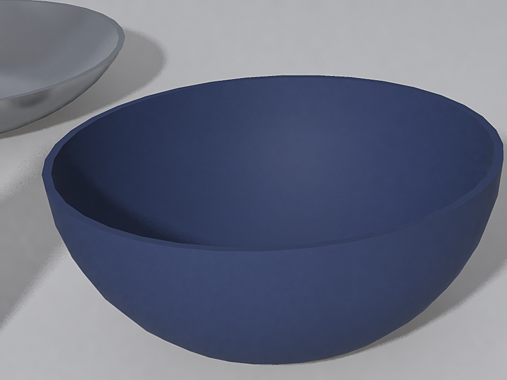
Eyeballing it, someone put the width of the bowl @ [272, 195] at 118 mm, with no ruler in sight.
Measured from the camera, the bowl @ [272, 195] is 593 mm away.
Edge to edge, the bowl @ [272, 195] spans 136 mm.
